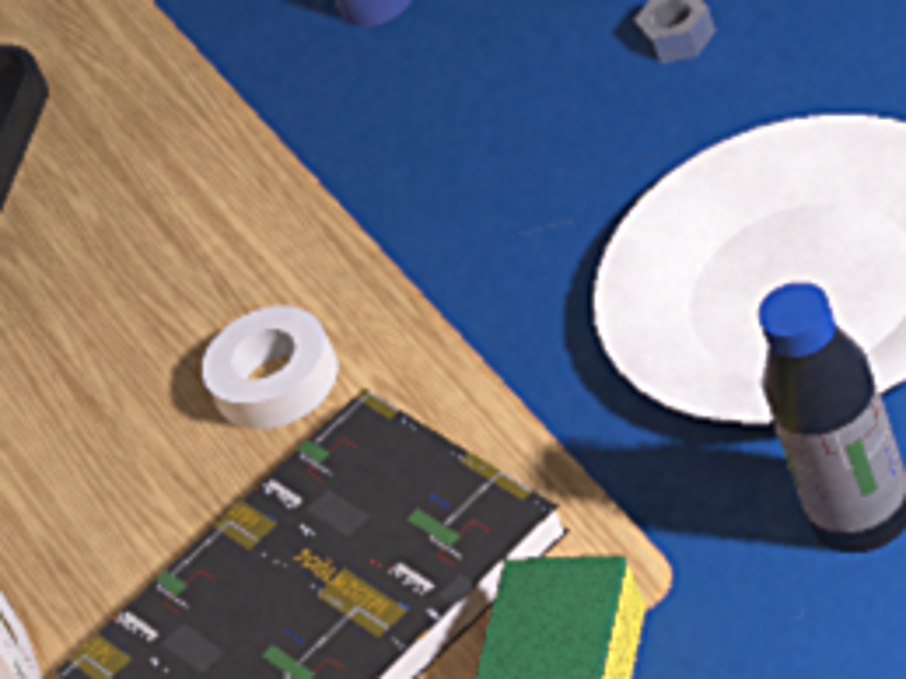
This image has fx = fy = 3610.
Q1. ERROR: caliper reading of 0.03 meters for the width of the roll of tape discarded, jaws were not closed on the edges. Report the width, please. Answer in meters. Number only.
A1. 0.06

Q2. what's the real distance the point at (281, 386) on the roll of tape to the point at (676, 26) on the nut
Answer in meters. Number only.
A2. 0.28

